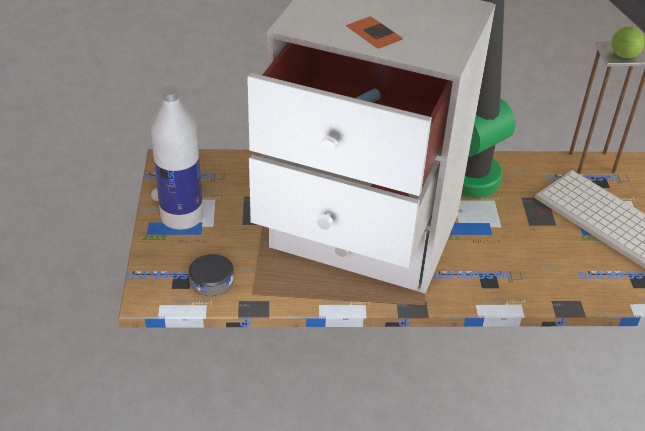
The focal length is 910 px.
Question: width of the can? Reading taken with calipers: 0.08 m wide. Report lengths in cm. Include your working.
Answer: Physical span ~ 8.0 cm (from the question)
There's nothing to calculate: the width is 8.0 cm.
